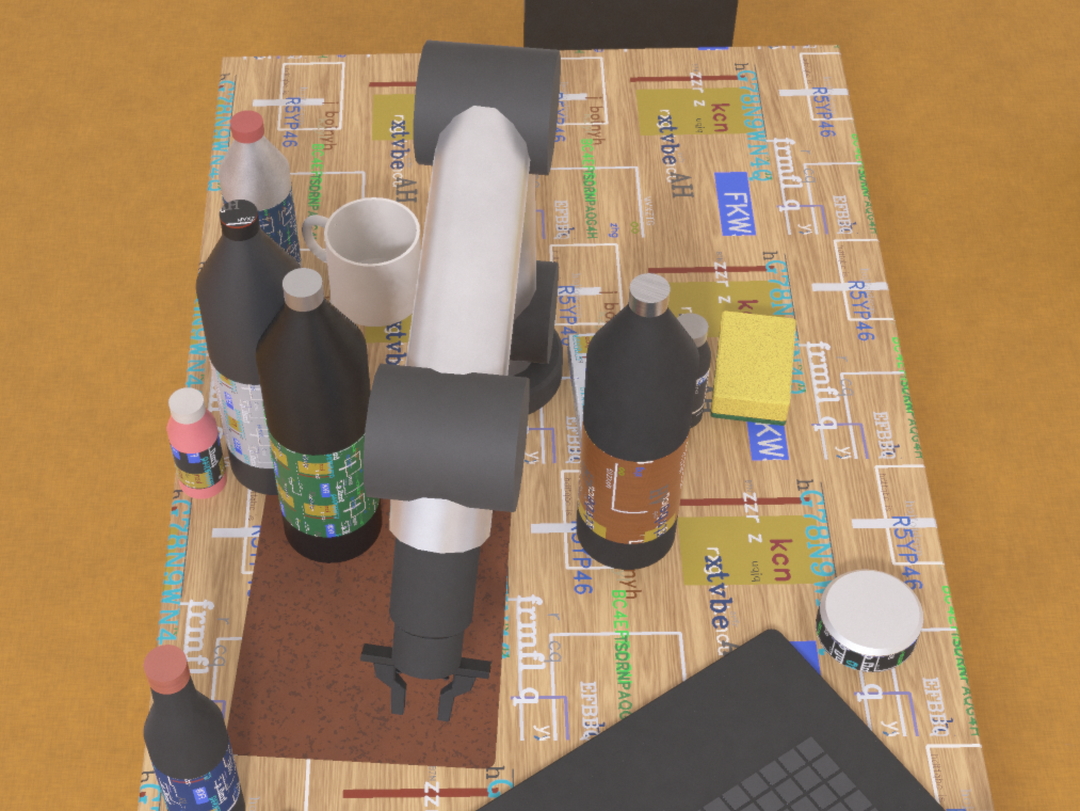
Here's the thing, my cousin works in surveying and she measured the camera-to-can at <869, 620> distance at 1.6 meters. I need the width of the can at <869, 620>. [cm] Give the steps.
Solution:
Depth: about 160.0 cm (from the question)
Opposite edges: (818, 608), (919, 633)
Span in pixels = sqrt((919 - 818)^2 + (633 - 608)^2) = 104 px
Focal length: about 1780 px
Physical span = depth * span in pixels / focal length = 160.0 * 104 / 1780 = 9.3 cm
